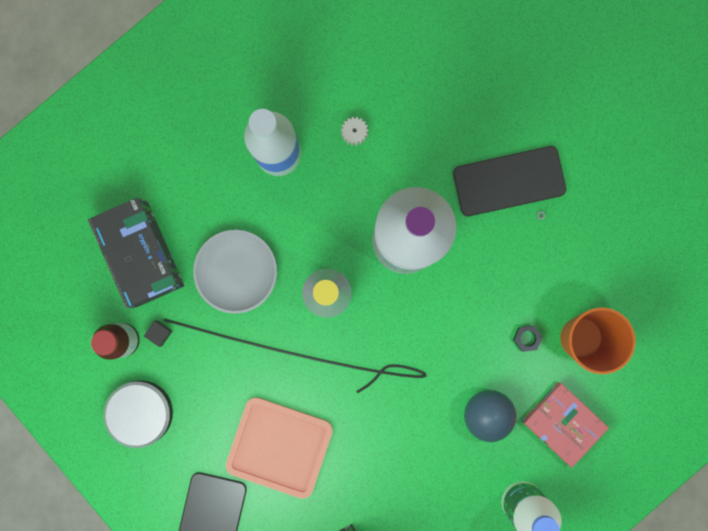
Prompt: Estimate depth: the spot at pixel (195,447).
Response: Approximately 1.34 metres

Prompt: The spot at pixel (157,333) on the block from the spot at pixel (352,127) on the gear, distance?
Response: Approximately 0.37 metres

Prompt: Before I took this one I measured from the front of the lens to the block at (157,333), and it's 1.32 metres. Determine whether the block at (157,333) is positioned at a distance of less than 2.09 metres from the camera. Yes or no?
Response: Yes

